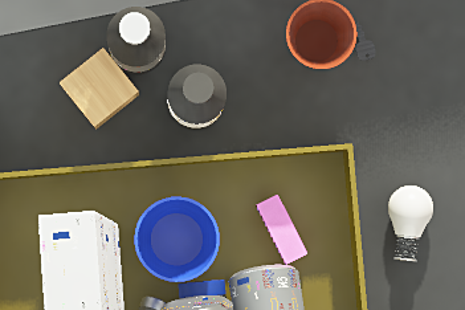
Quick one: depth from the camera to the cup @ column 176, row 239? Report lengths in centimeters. 258 centimeters
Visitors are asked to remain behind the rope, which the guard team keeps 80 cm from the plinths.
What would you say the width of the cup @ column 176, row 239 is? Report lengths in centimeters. 9 centimeters
